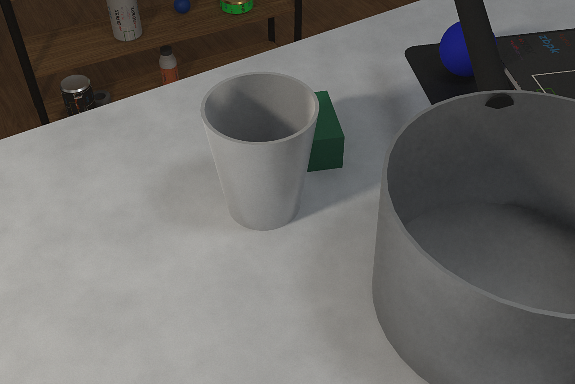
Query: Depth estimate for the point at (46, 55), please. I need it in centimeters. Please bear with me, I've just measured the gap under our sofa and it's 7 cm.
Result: 160
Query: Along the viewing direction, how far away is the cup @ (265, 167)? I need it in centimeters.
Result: 49
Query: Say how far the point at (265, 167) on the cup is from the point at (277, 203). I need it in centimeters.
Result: 5
